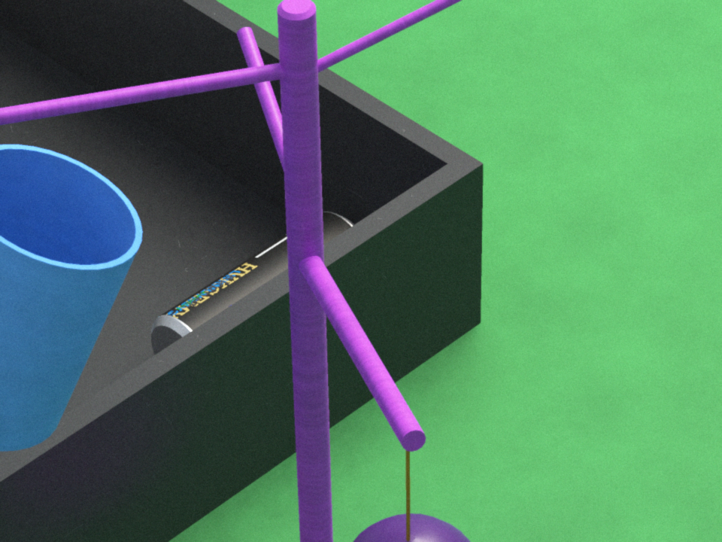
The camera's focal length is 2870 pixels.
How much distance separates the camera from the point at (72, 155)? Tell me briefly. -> Its depth is about 1.79 metres.
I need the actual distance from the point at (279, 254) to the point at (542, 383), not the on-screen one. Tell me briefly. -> My estimate is 0.17 metres.
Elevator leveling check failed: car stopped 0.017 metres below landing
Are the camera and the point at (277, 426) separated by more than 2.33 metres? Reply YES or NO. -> NO
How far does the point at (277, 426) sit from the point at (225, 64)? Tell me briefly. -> The distance is about 0.26 metres.
